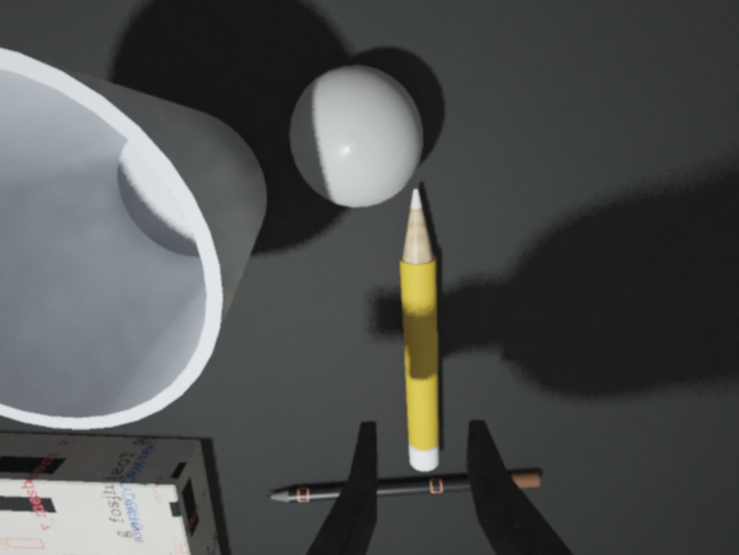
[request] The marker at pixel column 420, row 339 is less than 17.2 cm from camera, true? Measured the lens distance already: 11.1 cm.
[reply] yes
